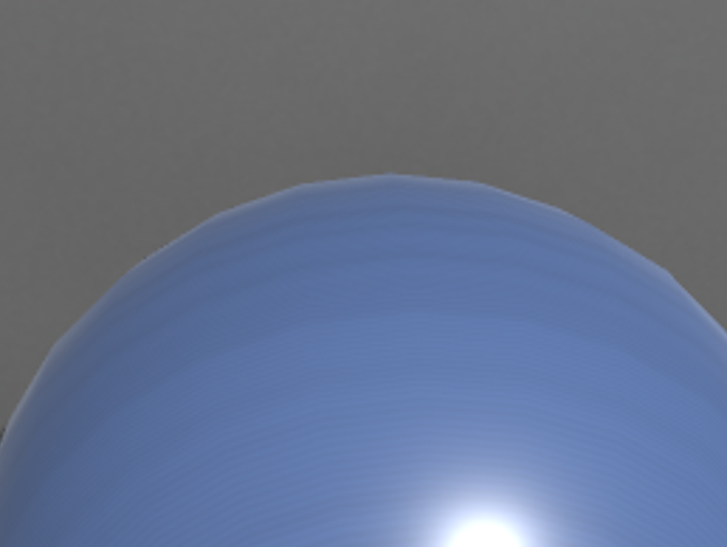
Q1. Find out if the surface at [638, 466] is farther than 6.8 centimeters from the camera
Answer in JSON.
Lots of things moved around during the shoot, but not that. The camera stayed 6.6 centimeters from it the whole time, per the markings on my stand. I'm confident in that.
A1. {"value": false}

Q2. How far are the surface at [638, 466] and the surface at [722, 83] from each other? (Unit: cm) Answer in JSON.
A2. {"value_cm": 4.7}

